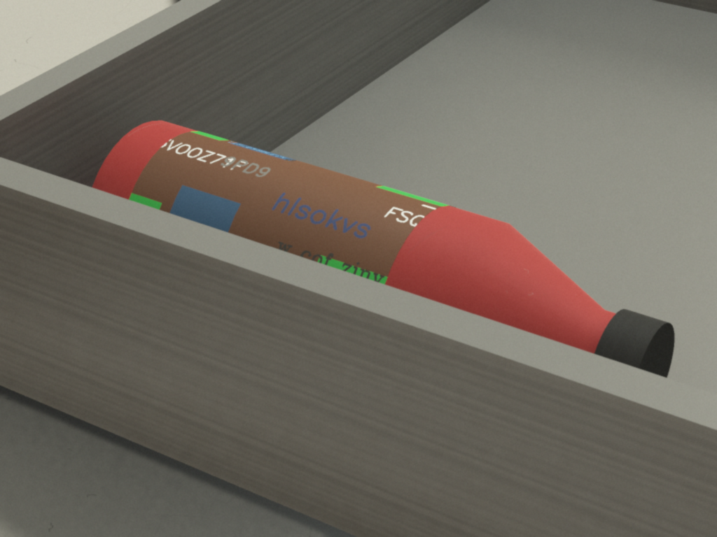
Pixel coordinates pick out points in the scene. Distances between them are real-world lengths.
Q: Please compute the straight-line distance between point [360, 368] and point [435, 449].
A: 0.028 m
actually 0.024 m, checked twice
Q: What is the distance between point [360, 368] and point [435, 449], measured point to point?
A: 0.024 m
